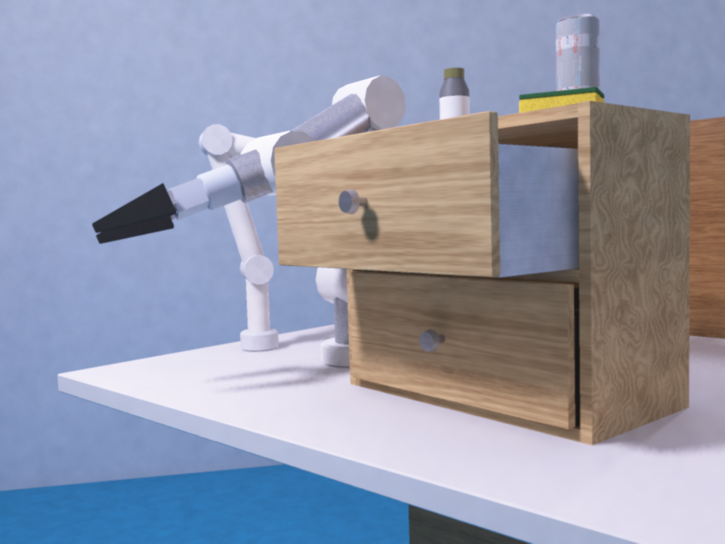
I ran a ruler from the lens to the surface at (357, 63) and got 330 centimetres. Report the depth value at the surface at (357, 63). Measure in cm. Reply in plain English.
It's 330 centimetres away.
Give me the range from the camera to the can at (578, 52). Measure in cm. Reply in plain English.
Depth: 86 centimetres.
